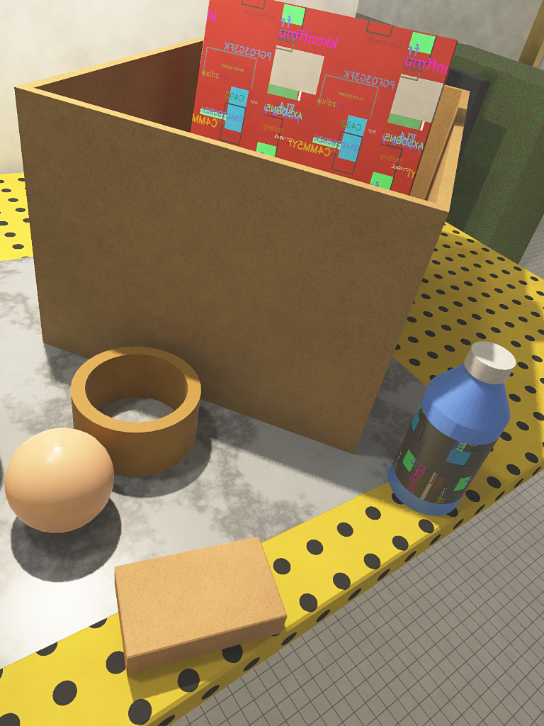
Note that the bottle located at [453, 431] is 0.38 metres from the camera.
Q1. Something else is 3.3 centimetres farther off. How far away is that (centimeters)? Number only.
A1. 41.3

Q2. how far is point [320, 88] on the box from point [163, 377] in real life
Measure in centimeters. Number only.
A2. 29.8

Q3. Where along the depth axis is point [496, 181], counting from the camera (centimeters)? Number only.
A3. 229.3

